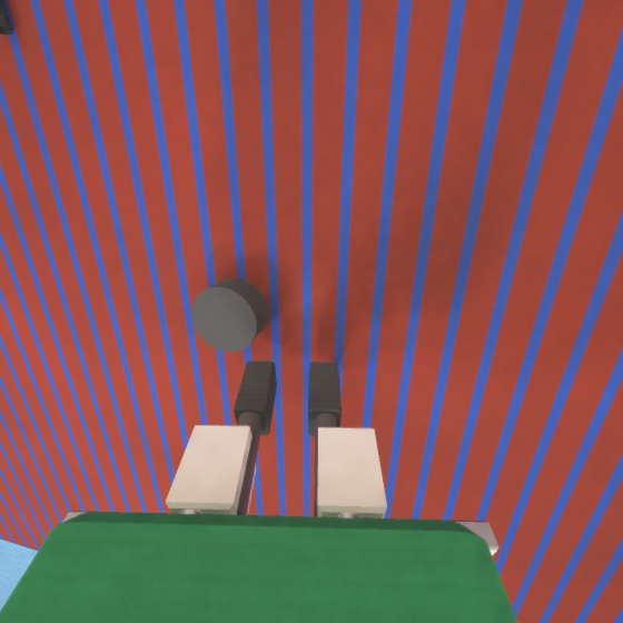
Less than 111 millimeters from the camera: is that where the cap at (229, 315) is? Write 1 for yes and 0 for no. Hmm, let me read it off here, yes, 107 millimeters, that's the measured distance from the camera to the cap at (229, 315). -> 1.
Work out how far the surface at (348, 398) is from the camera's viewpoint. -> The surface at (348, 398) is at a depth of 123 millimeters.
